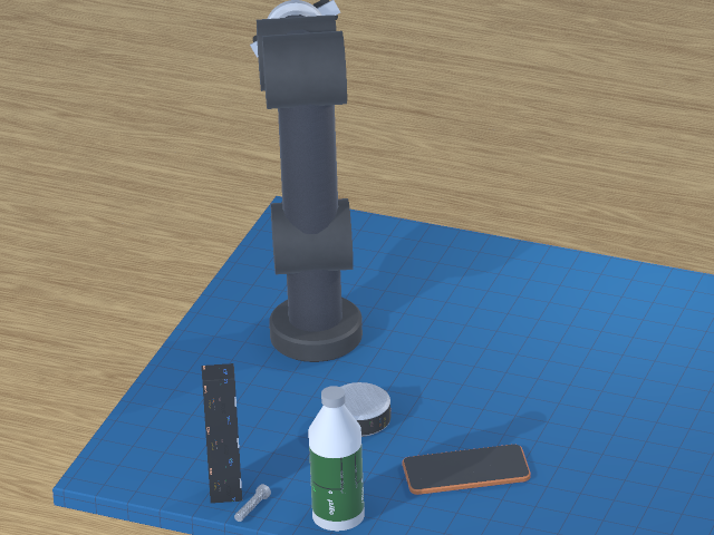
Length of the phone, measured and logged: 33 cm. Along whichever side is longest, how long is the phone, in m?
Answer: 0.33
